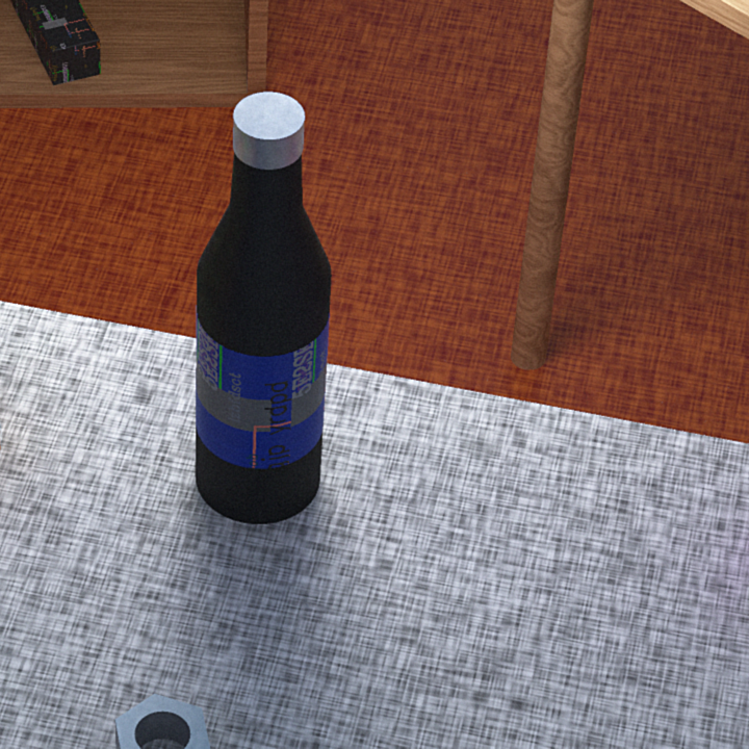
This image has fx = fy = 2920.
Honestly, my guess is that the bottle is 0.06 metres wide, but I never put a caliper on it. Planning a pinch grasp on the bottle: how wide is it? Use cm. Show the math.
Distance from the camera ≈ 129.6 cm
Edges: (197, 307), (329, 309)
Size in pixels = √((329 − 197)² + (309 − 307)²) = 132 px
Physical size = distance from the camera × size in pixels ÷ focal length = 129.6 × 132 ÷ 2920 = 5.9 cm
